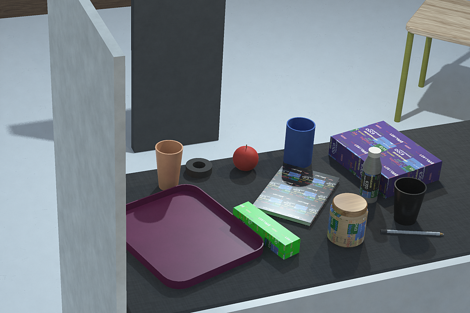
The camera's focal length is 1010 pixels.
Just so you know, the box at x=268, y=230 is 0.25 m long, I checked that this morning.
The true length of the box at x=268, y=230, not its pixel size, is 0.25 m.
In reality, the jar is 0.11 m wide.
